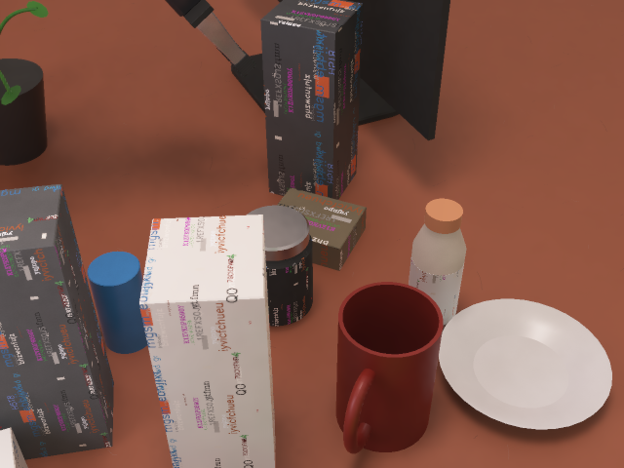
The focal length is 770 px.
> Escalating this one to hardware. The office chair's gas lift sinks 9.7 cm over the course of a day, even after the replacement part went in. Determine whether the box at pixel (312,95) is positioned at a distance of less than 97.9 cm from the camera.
Yes.
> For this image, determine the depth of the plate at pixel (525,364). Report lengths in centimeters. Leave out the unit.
65.6
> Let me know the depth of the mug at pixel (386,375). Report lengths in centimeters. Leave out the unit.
53.6
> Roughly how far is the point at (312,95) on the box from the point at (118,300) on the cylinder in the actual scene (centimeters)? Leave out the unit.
27.6
